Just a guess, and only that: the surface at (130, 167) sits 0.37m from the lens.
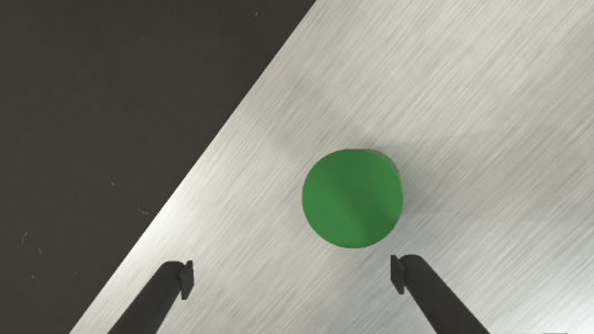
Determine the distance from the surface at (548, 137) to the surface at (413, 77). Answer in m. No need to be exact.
0.08
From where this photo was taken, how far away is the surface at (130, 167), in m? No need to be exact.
0.3
